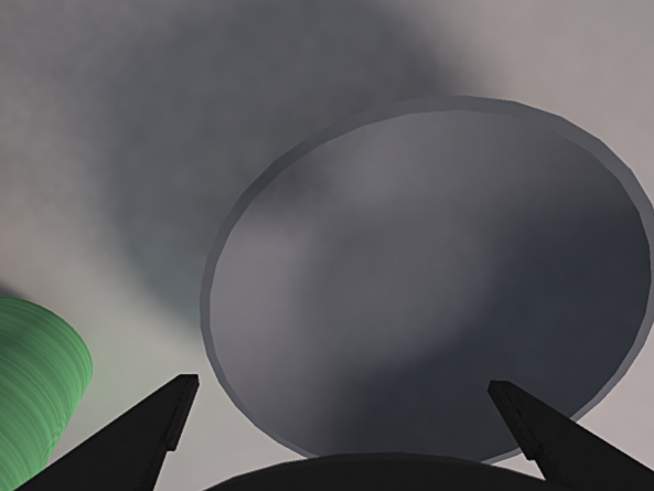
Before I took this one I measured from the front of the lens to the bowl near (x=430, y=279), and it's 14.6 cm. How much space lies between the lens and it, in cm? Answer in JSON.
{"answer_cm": 14.6}
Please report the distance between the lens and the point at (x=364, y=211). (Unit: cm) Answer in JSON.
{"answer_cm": 13.4}
